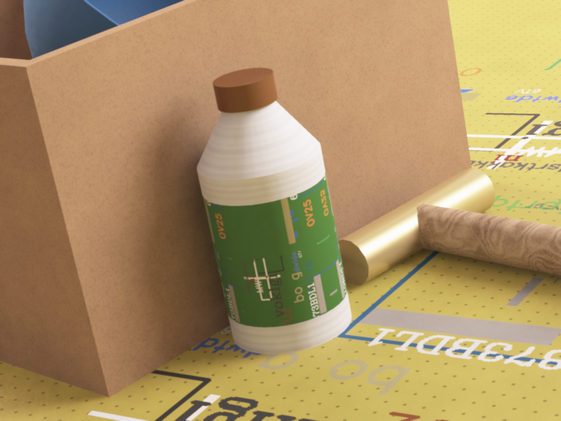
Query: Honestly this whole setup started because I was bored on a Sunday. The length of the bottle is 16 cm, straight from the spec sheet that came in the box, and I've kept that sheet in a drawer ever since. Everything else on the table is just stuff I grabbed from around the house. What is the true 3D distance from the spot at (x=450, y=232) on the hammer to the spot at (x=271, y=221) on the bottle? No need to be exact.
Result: 14 cm
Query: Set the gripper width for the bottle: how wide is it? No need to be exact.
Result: 7 cm
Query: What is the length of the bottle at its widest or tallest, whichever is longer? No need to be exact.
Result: 16 cm
